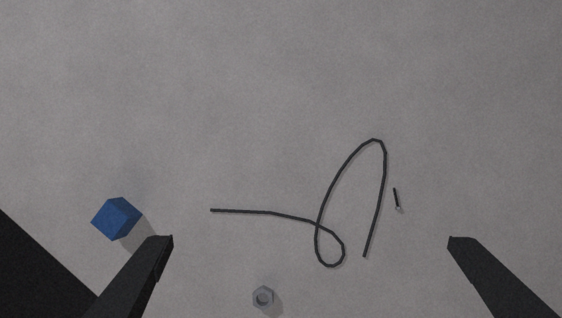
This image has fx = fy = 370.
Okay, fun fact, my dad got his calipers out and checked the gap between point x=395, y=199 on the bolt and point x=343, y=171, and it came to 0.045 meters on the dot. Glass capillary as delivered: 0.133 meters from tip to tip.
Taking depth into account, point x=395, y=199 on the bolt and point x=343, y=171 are 0.045 meters apart.
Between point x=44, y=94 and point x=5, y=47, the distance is 0.056 meters.
